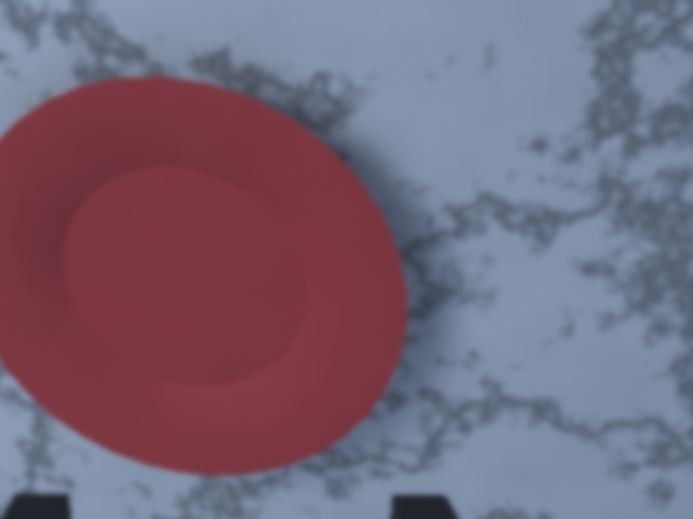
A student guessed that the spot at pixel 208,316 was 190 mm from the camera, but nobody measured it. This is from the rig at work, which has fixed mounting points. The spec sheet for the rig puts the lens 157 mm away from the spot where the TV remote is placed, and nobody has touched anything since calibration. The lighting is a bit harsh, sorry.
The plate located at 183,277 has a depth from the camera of 340 mm.
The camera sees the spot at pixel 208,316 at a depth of 347 mm.
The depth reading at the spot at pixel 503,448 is 364 mm.
